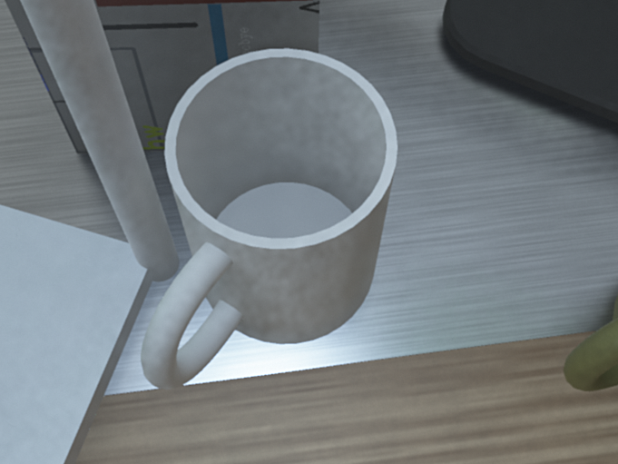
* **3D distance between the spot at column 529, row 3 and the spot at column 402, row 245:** 12.1cm
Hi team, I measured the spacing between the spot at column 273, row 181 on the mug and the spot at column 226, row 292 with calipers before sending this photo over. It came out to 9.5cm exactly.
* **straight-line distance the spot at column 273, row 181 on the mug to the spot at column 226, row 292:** 9.5cm
